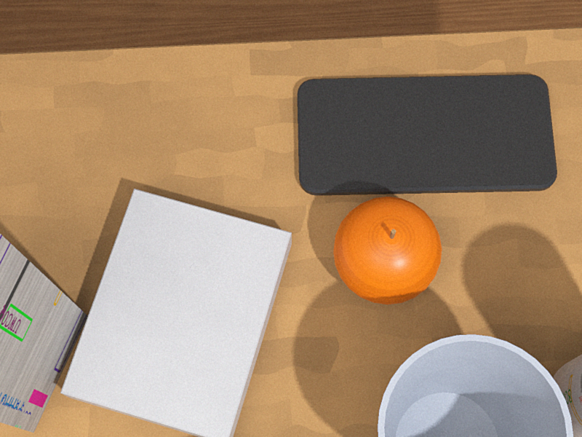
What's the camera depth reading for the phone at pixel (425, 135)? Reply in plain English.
Depth: 0.58 m.
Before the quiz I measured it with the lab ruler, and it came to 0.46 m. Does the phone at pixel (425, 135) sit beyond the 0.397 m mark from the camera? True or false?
True.
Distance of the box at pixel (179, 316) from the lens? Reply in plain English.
The camera is 0.422 m from the box at pixel (179, 316).
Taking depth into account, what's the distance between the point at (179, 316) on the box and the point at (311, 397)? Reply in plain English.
0.07 m
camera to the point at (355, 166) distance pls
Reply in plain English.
Depth: 0.456 m.
